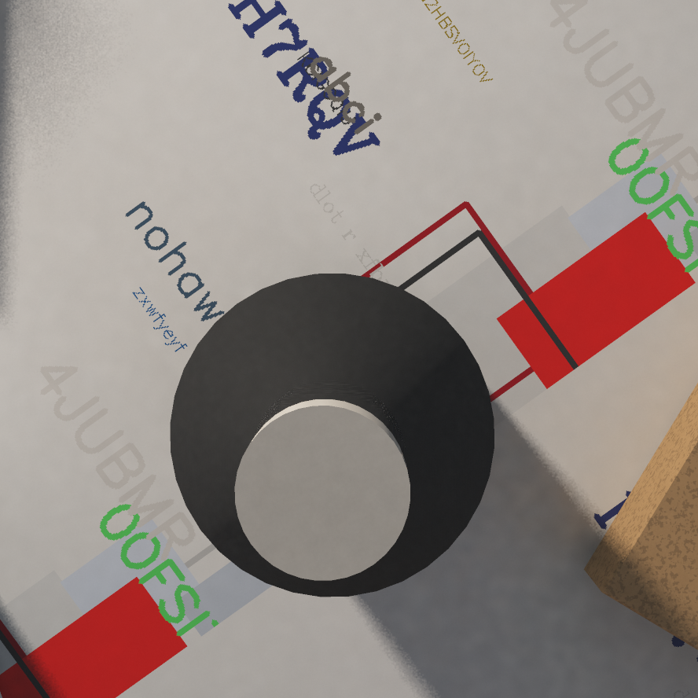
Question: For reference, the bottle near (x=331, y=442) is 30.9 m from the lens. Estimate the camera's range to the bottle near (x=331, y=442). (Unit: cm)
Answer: It looks closer to 30.9 centimetres, so I'd double-check that 30.9 m.

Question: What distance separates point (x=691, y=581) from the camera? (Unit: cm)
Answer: roughly 56.5 centimetres

